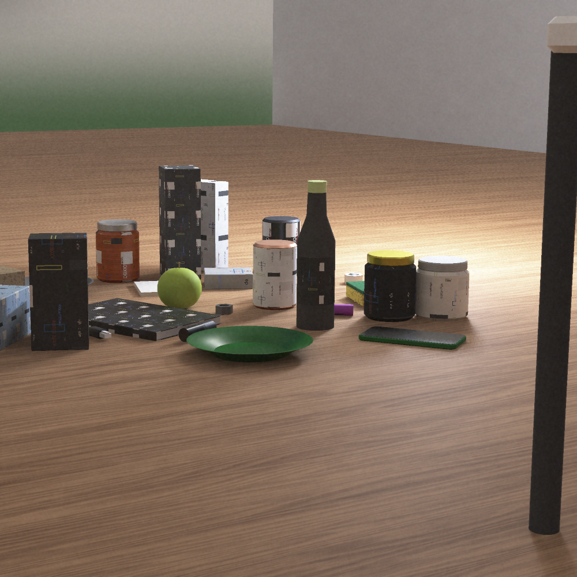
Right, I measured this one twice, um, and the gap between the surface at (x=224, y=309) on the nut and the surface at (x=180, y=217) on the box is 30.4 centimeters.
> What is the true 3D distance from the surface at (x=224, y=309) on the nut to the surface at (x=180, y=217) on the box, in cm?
30.4 centimetres
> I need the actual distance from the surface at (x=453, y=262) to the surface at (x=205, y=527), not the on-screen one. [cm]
85.6 centimetres
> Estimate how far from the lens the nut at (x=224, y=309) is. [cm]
182.3 centimetres
